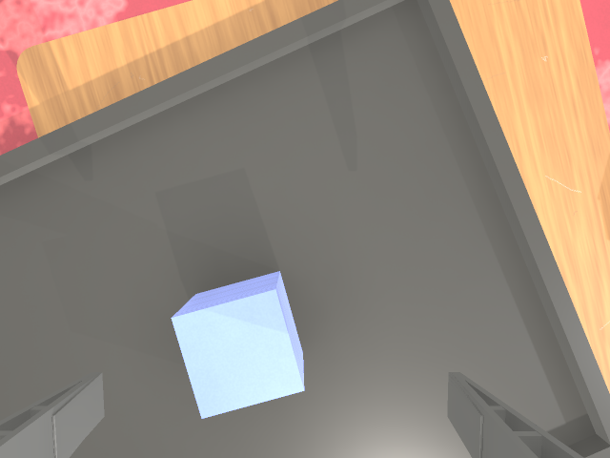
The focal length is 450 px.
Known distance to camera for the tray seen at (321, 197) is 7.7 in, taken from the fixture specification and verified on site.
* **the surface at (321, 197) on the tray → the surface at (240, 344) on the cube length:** 2.8 in
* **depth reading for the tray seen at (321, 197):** 7.7 in
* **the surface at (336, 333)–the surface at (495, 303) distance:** 2.8 in
